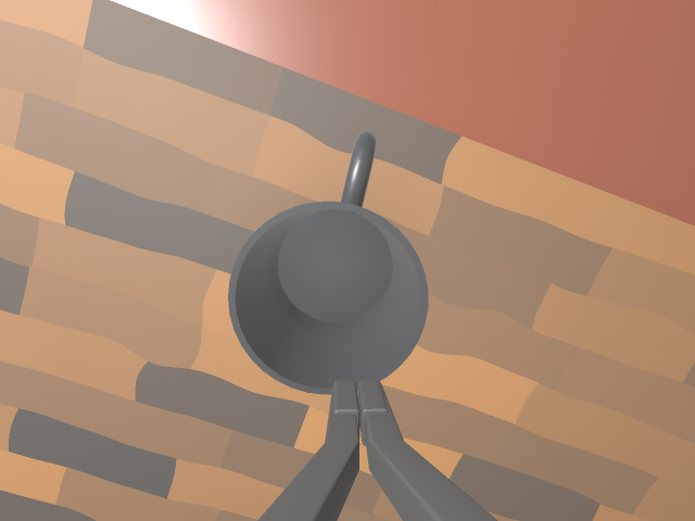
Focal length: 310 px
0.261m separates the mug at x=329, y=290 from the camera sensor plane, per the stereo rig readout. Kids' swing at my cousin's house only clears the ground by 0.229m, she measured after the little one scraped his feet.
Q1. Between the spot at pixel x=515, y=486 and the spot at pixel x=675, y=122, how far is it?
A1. 0.345m

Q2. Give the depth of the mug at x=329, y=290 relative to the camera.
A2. 0.261m

